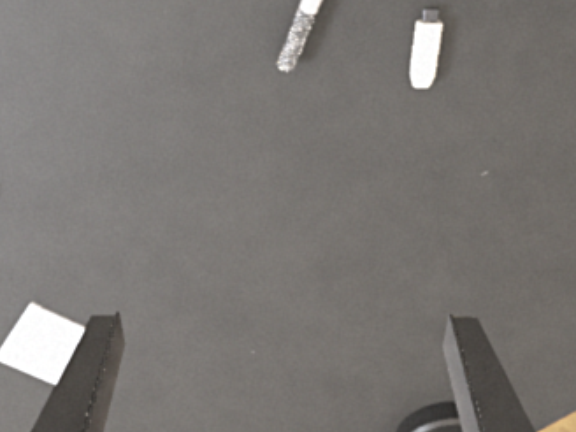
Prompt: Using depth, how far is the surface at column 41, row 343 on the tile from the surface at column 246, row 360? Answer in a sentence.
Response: I get 6 inches.

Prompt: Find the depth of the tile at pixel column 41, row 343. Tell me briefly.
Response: Roughly 20.6 inches from the viewpoint.

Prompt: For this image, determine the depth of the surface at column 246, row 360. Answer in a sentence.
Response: The depth is 21 inches.

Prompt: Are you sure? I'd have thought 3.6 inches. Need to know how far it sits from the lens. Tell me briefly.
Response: 21 inches from the camera.

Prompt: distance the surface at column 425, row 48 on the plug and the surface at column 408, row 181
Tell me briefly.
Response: Estimated: 3.6 inches.

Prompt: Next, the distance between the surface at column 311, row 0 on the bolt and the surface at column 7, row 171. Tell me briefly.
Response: Straight line: 8.5 inches.

